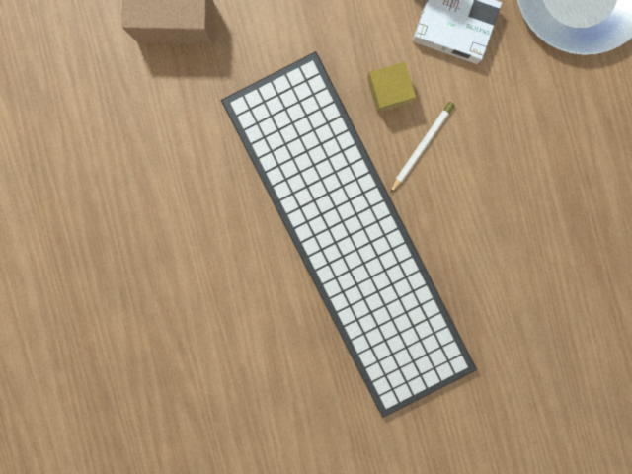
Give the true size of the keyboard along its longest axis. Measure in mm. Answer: 432
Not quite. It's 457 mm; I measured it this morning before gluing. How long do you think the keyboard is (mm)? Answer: 457
